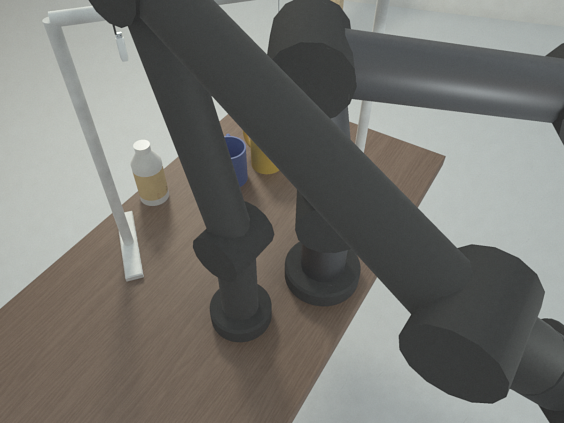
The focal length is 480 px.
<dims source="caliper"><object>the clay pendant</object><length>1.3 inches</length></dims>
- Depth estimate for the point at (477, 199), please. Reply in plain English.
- Depth: 78 inches.
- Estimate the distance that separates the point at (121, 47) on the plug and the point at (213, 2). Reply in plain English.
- Somewhere around 10.5 inches.
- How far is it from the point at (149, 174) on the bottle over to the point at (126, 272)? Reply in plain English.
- roughly 7.5 inches
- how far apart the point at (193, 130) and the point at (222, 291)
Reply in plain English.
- Around 11.1 inches, point to point.
